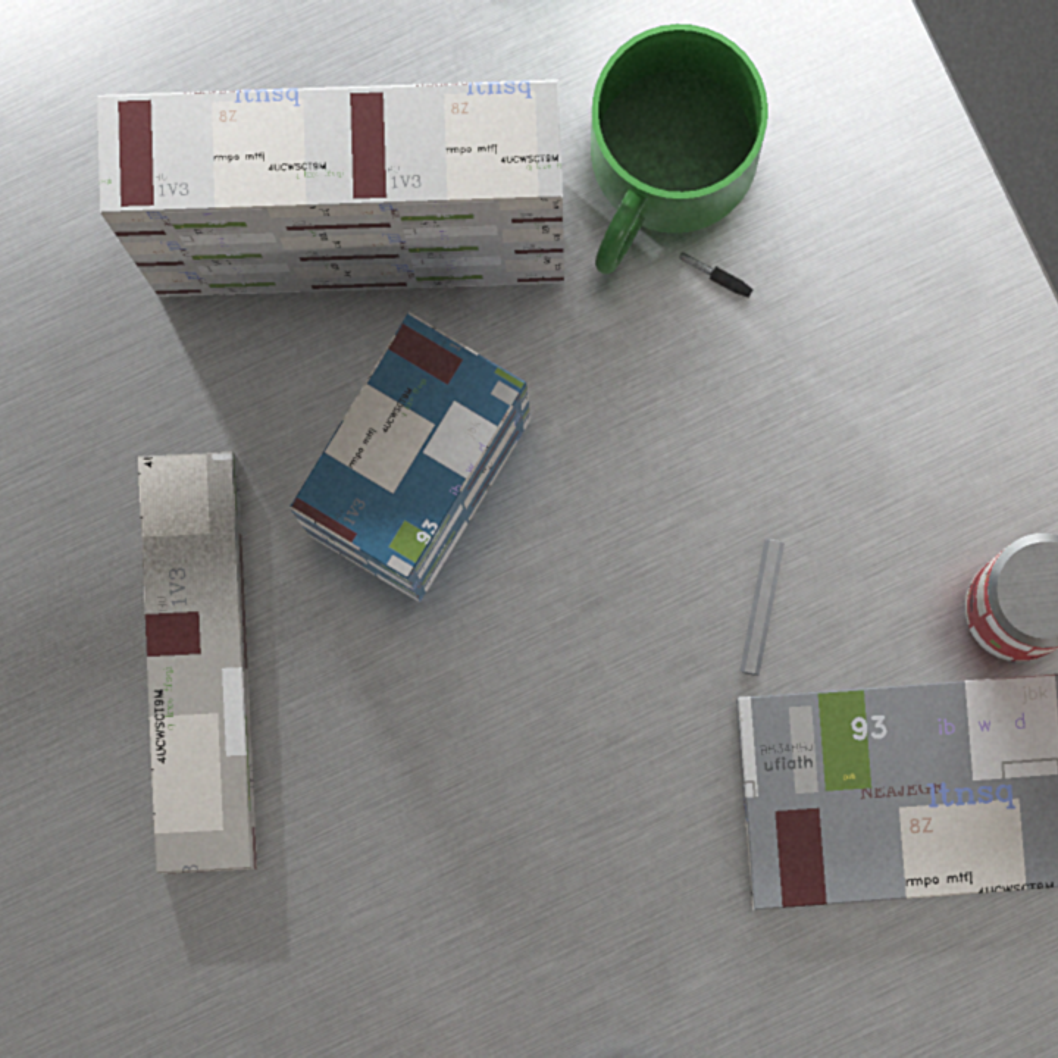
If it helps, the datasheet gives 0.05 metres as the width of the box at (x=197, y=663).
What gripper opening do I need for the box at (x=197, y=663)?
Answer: 0.05 metres.
